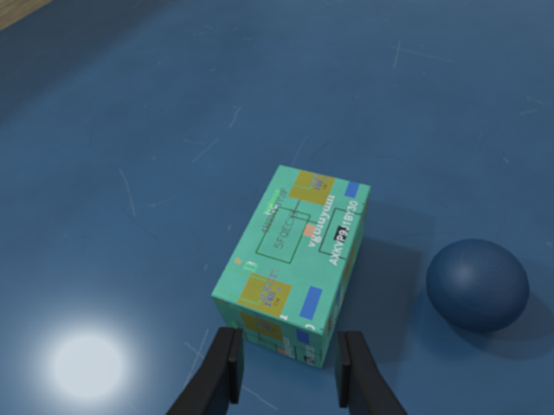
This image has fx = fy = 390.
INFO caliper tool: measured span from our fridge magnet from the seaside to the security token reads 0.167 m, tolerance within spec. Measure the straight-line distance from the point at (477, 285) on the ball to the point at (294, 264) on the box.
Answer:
roughly 0.101 m
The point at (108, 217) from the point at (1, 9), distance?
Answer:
roughly 0.446 m
